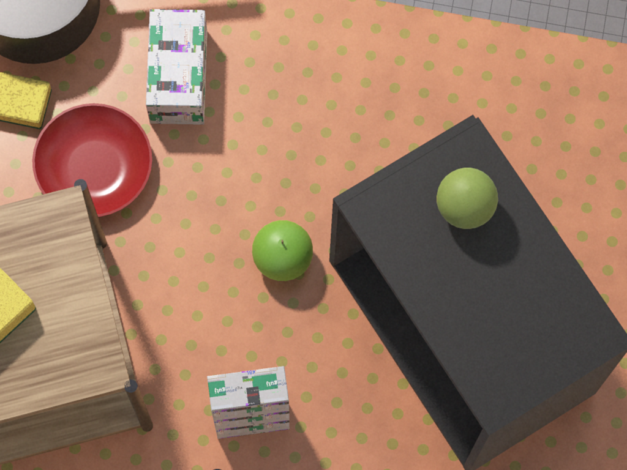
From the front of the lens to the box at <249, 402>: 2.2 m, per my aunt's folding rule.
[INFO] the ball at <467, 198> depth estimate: 2.11 m.
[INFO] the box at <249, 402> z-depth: 2.2 m.
